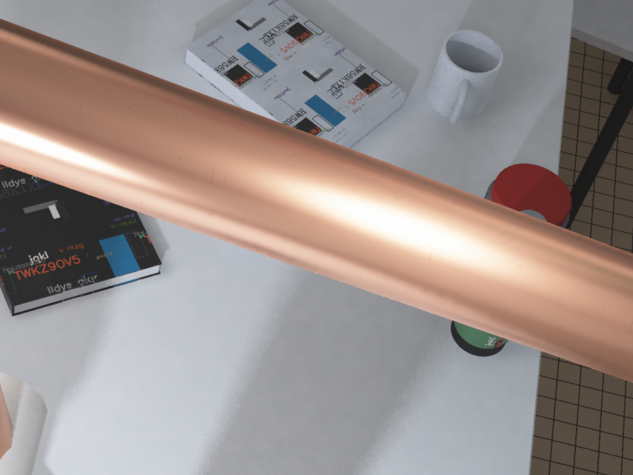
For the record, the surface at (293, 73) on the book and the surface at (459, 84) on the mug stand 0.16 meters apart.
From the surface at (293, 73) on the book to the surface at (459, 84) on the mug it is 0.16 meters.
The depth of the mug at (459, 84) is 1.37 meters.
